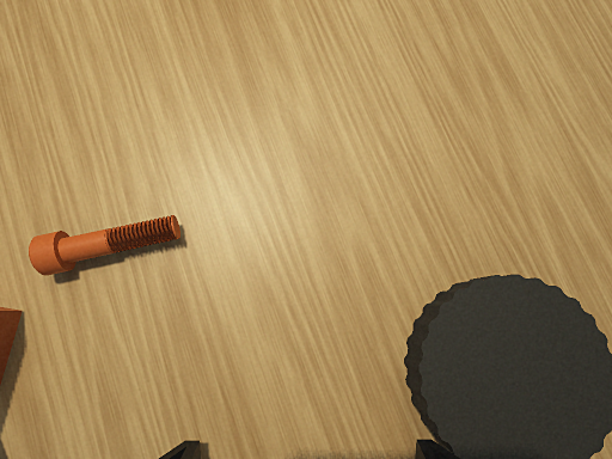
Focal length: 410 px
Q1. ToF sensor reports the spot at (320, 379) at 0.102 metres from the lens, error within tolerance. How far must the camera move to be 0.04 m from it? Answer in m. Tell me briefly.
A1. That would be 0.062 m.

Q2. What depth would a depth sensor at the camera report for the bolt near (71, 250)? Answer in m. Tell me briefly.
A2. It's 0.098 m away.

